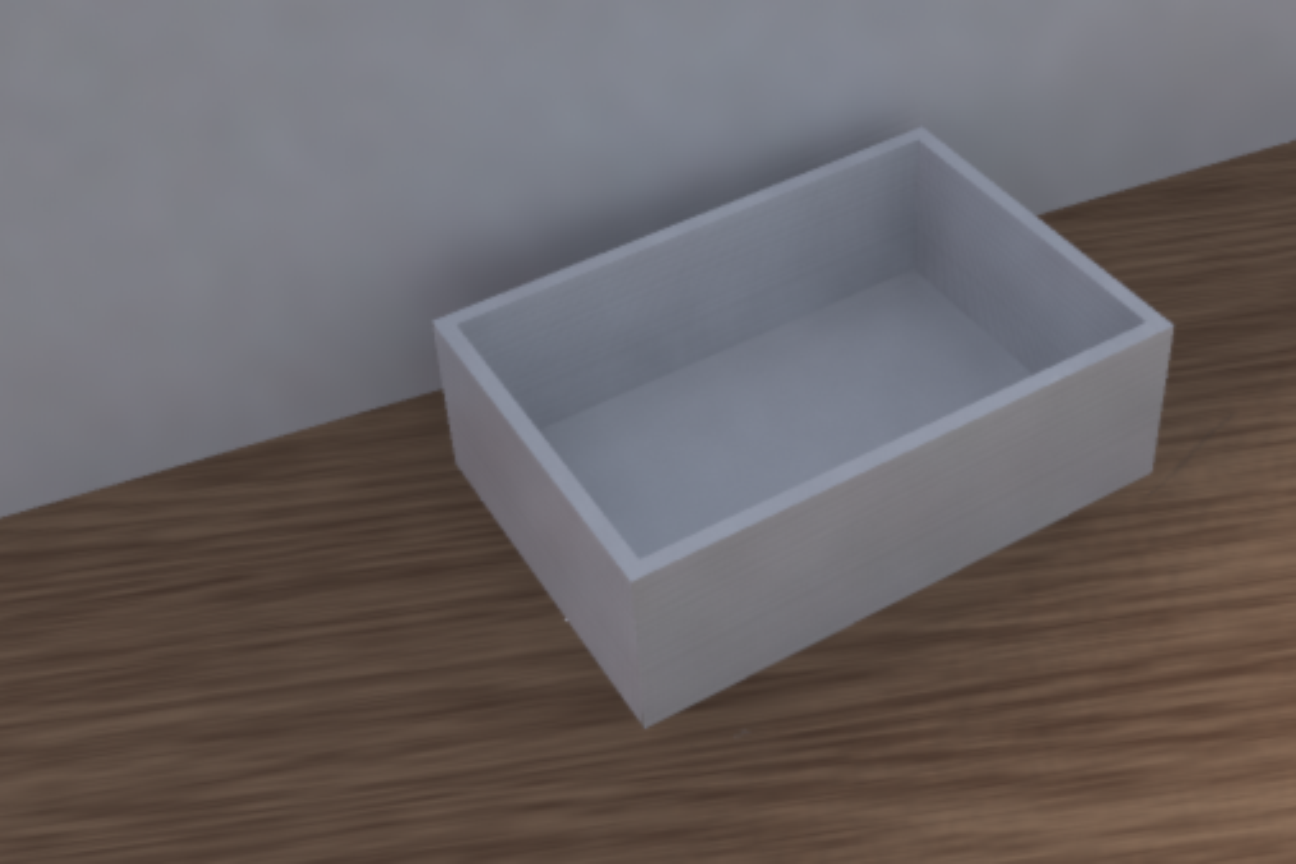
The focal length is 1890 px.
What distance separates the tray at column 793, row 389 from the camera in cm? 38.8
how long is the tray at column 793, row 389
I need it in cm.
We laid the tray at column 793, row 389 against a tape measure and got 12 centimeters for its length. 12
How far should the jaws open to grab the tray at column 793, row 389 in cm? 8.5
